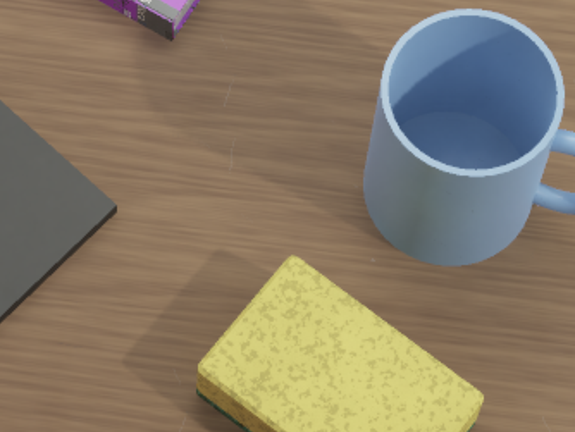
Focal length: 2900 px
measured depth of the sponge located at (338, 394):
4.1 feet
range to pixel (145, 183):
4.4 feet
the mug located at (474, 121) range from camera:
4.4 feet
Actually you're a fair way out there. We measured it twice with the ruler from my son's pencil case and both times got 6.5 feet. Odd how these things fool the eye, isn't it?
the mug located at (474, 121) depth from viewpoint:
6.5 feet
